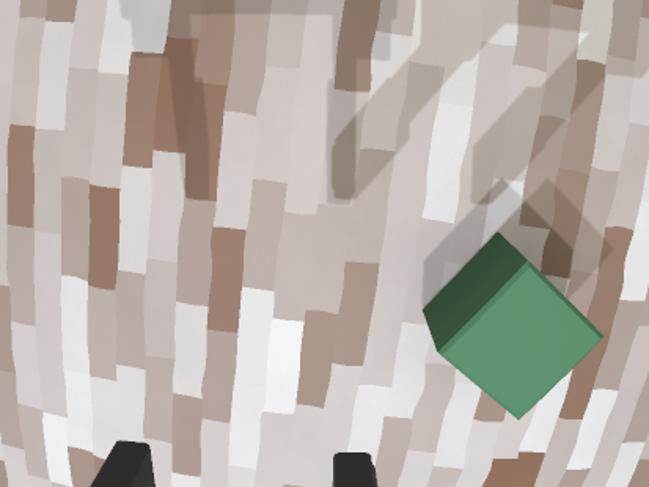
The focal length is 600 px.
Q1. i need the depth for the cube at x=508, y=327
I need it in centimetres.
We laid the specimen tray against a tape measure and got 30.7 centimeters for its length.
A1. About 19.3 centimeters.

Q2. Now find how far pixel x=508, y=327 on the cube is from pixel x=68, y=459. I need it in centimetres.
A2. About 21.5 centimeters.

